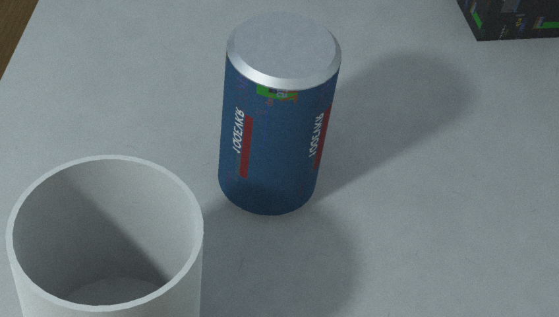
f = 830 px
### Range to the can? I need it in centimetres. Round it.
~46 cm

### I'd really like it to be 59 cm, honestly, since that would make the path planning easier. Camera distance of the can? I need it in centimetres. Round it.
~46 cm

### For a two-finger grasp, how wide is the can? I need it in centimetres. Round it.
~6 cm

